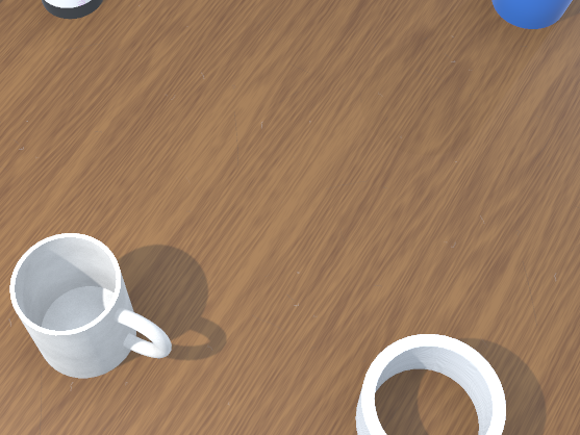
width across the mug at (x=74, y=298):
7.1 centimeters
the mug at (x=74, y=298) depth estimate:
72.4 centimeters
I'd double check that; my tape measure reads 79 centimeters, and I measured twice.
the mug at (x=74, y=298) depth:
79 centimeters
